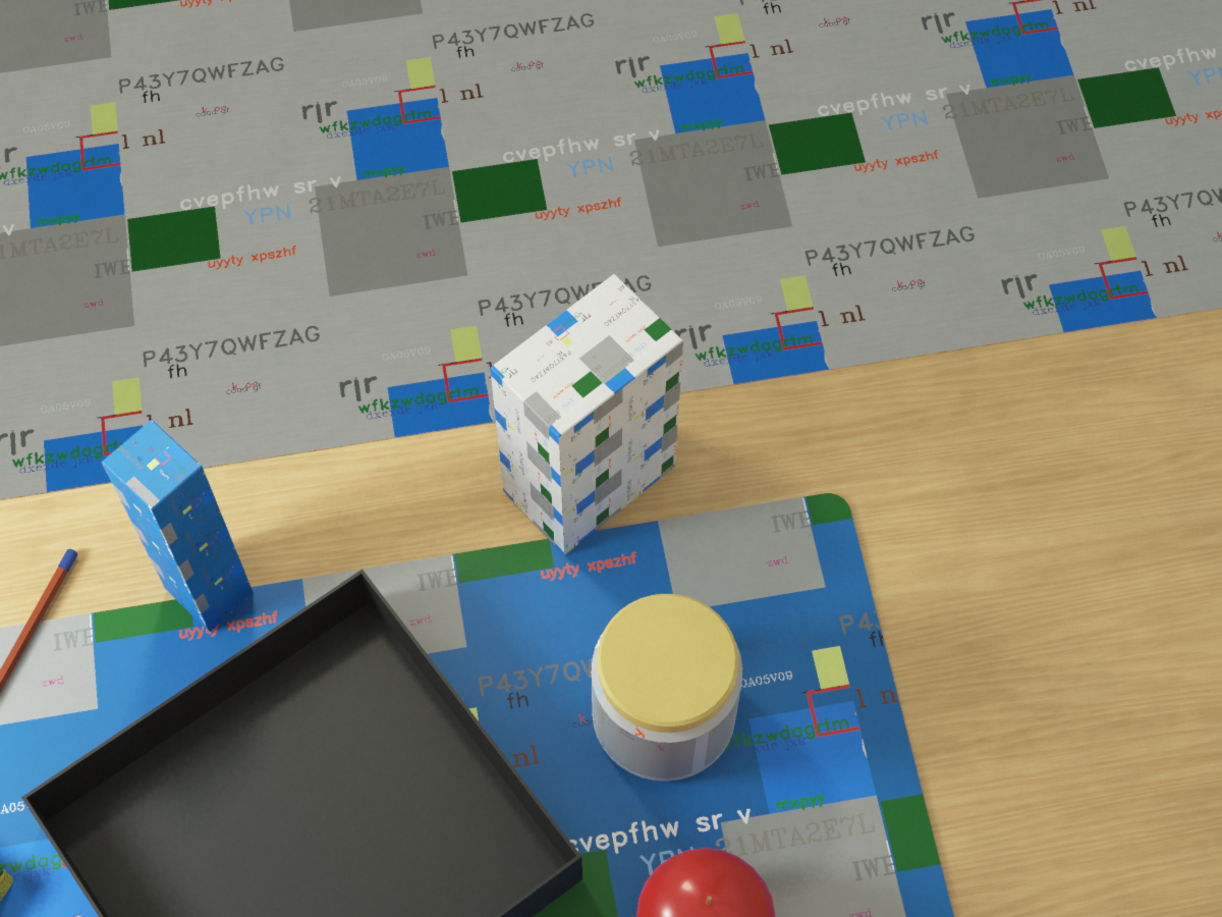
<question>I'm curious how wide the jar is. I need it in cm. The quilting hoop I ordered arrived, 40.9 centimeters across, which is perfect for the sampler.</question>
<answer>approximately 8.6 centimeters</answer>
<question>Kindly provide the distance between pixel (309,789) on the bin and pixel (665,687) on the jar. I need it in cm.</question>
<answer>approximately 23.7 centimeters</answer>
